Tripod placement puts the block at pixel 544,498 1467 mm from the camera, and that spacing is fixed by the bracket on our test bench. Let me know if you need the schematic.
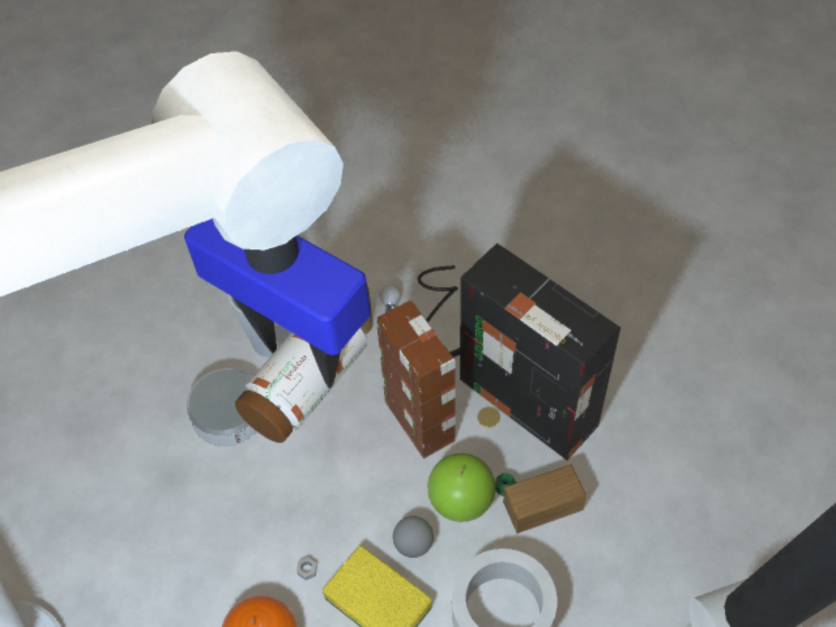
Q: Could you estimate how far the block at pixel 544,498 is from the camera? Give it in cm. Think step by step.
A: Depth = 146.7 cm (as stated)
So the depth is 146.7 cm.
